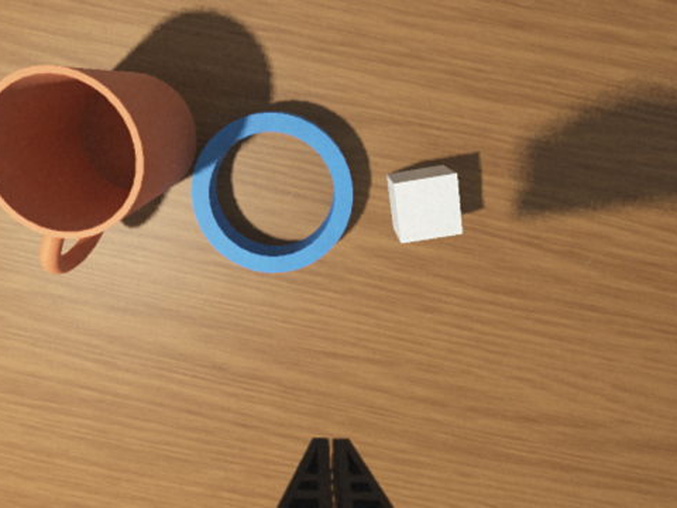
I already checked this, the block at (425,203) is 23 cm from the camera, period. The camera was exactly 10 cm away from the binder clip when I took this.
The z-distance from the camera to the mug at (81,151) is 23.8 cm.
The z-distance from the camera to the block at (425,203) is 23 cm.
